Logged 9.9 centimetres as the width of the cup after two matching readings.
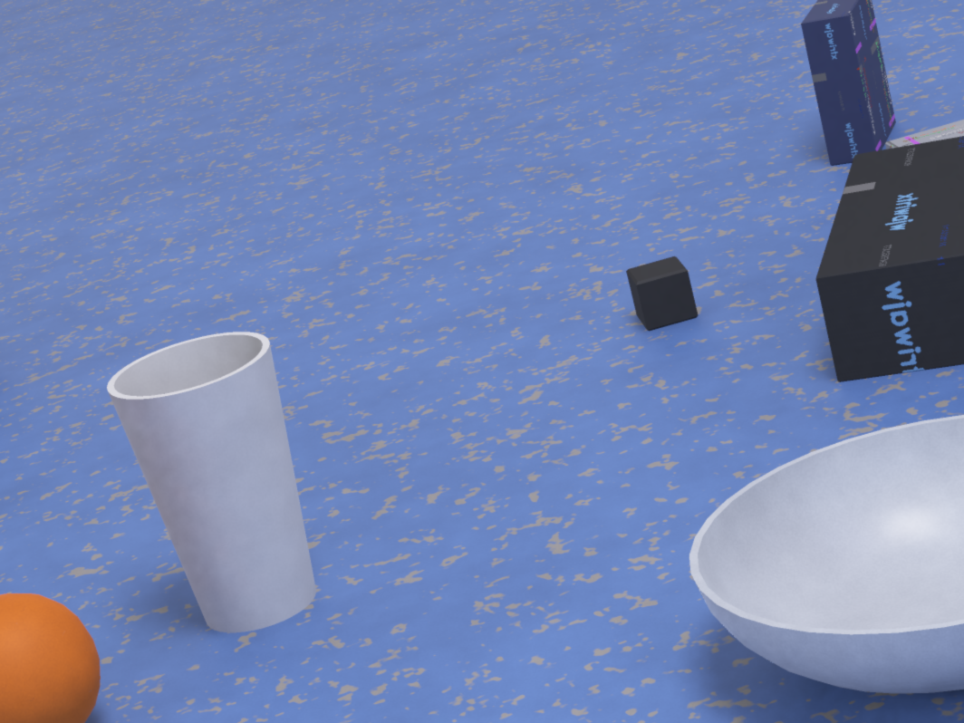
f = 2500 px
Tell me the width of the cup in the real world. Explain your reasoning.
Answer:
True span ≈ 9.9 cm (as stated)
No estimate is needed, so the answer is 9.9 cm.
